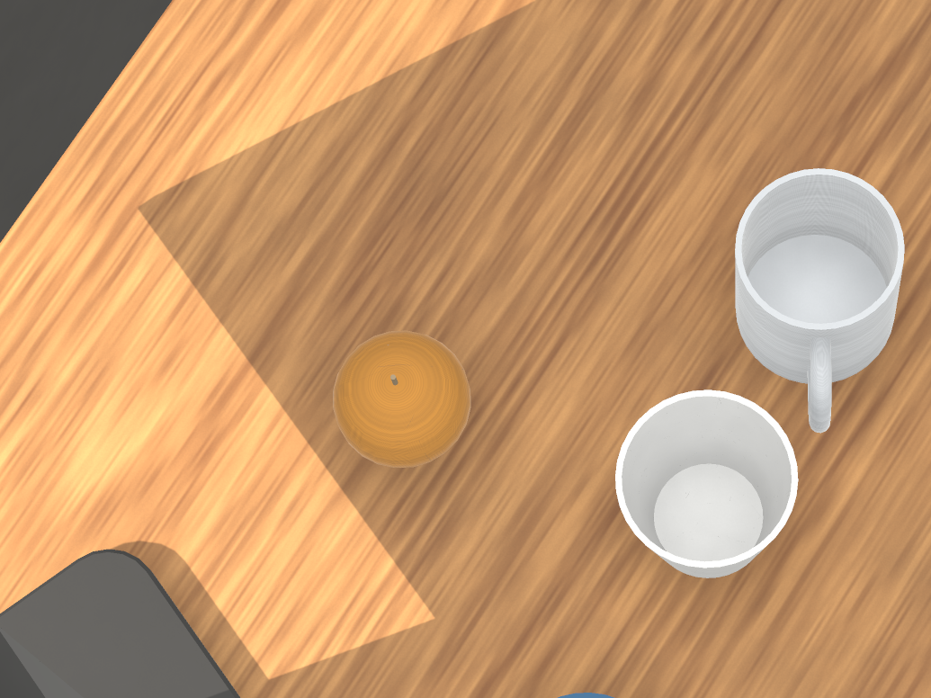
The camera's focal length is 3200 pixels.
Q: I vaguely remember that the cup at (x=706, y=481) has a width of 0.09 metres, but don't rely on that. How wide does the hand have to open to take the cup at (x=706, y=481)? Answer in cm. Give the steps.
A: Distance ≈ 149.4 cm
Opposite edges: (643, 542), (769, 415)
Span in pixels = √((769 - 643)² + (542 - 415)²) = 179 px
True span = distance · span in pixels / focal length = 149.4 · 179 / 3200 = 8.4 cm
